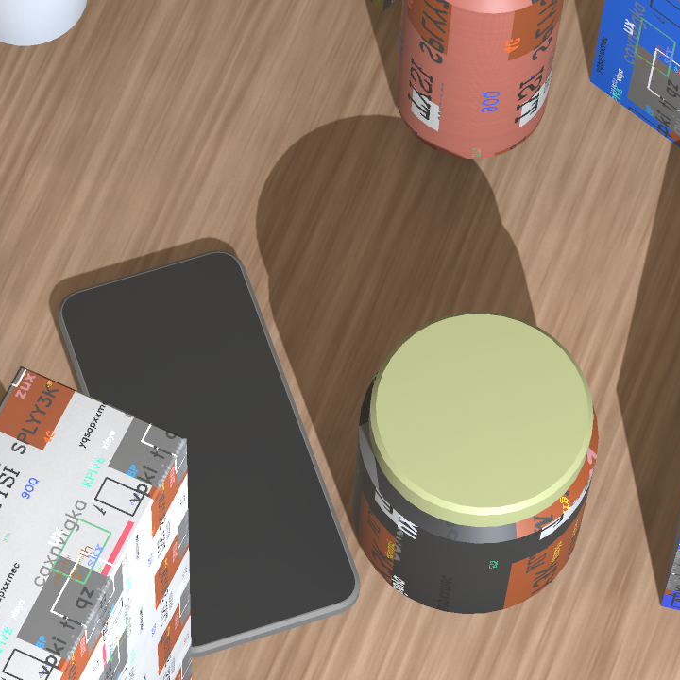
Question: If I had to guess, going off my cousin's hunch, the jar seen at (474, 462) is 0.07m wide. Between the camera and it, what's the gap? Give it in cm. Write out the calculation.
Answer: Physical size ~ 8.5 cm
Endpoints: (357, 449), (591, 475)
Size in pixels = sqrt((591 - 357)**2 + (475 - 449)**2) = 235 px
Focal length ~ 3640 px
Distance = focal length * physical size / size in pixels = 3640 * 8.5 / 235 = 131.7 cm
